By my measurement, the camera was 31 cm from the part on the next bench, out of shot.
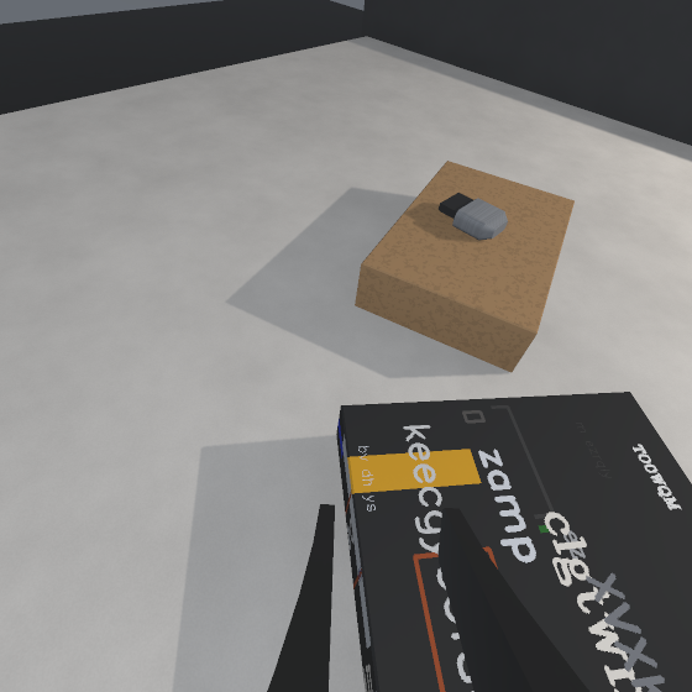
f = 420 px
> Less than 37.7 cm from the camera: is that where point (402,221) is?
Yep.
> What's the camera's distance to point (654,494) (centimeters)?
About 17 cm.
